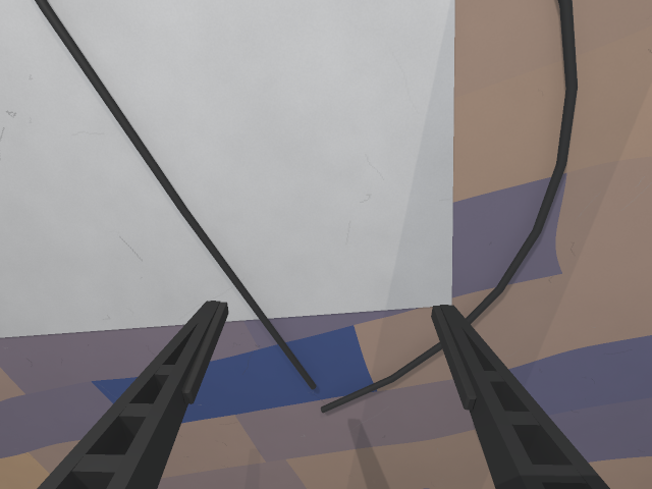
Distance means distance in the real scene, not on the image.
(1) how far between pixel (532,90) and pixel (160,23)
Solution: Around 5.8 inches.
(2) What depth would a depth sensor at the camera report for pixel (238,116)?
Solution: Roughly 6.2 inches from the viewpoint.
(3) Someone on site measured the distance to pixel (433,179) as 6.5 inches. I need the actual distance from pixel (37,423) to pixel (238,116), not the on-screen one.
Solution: 10.5 inches
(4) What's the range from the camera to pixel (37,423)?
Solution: The depth is 10.4 inches.
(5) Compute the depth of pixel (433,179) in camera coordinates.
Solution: You said it's 6.5 inches.
